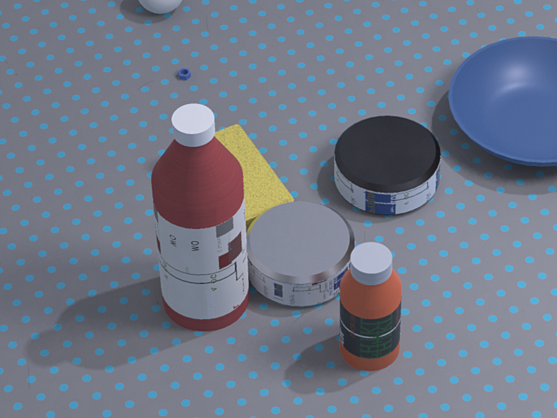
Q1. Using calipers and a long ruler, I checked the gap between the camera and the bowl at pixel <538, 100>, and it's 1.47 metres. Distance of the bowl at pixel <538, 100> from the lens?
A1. 1.47 metres

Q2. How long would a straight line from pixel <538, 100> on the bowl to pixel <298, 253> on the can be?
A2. 0.23 metres

